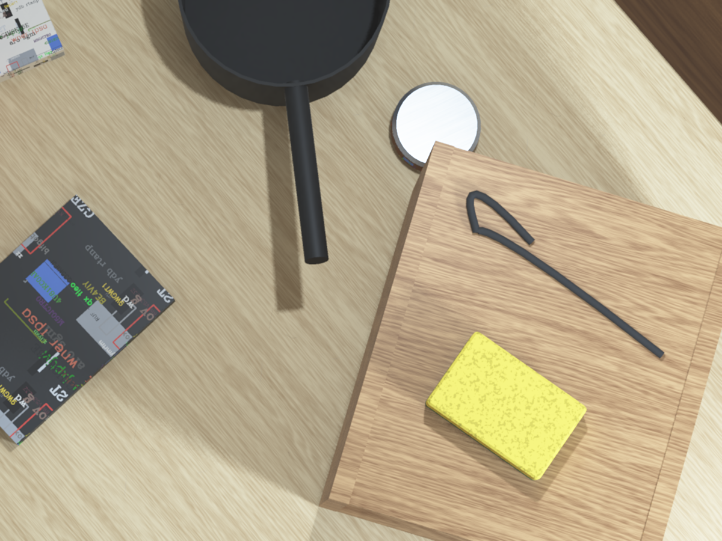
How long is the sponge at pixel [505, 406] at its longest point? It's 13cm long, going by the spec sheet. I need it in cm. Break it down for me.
True size = 13.0 cm (your figure)
So the length is 13.0 cm.
